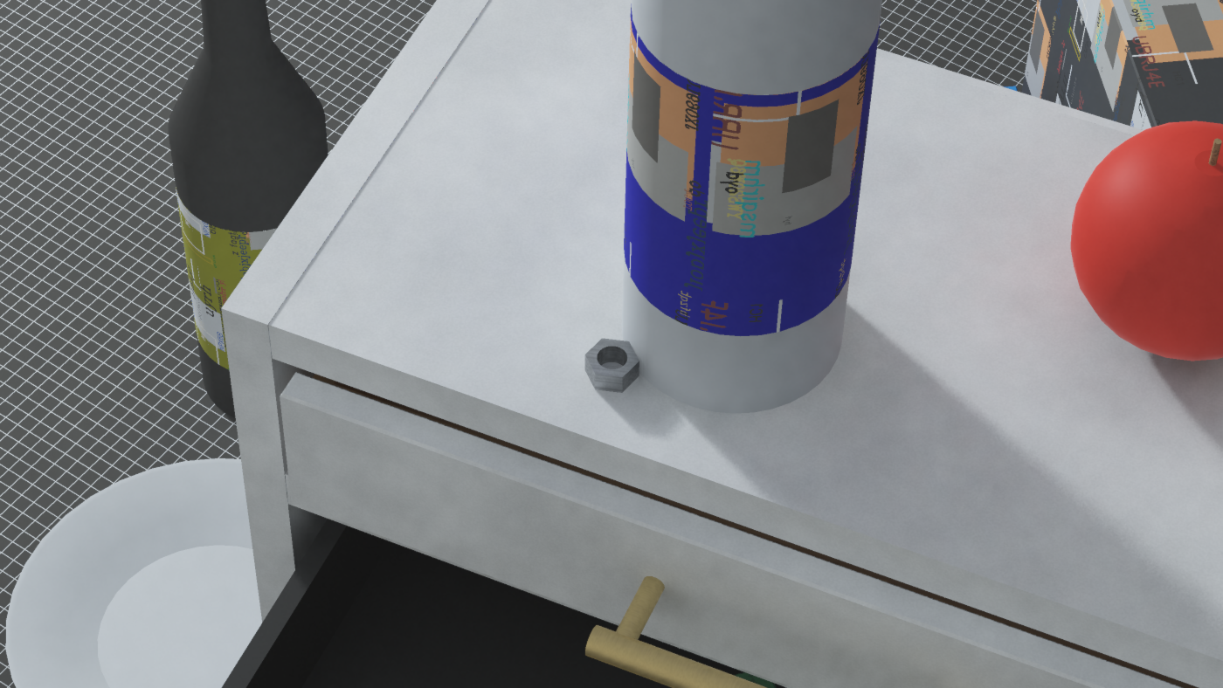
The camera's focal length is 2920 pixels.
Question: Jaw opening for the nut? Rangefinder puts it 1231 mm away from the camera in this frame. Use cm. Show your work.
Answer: Depth ≈ 123.1 cm (from the question)
Opposite edges: (585, 362), (639, 368)
Size in pixels = √((639 - 585)² + (368 - 362)²) = 54 px
True size = depth × size in pixels / focal length = 123.1 × 54 / 2920 = 2.3 cm
